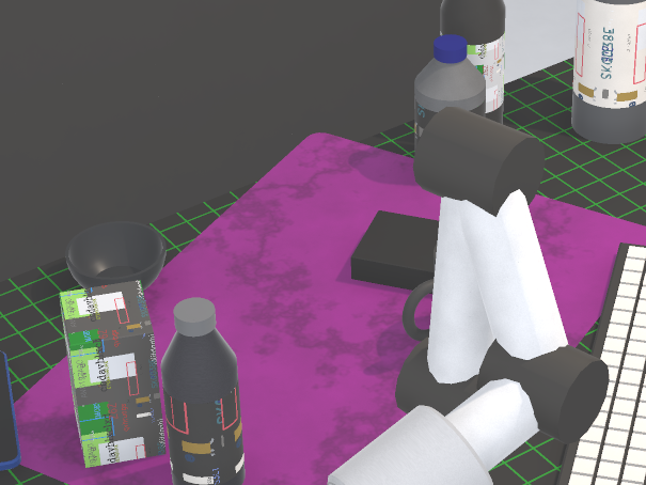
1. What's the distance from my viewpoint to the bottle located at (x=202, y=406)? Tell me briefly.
Looks like 1.47 metres.
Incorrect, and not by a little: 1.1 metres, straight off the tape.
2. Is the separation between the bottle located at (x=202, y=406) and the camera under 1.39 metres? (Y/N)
Y
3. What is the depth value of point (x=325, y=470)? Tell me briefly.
The depth is 1.16 metres.
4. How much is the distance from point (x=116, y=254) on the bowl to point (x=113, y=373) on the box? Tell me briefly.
It comes to 0.21 metres.
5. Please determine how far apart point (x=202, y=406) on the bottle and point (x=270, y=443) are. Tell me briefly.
It comes to 0.09 metres.
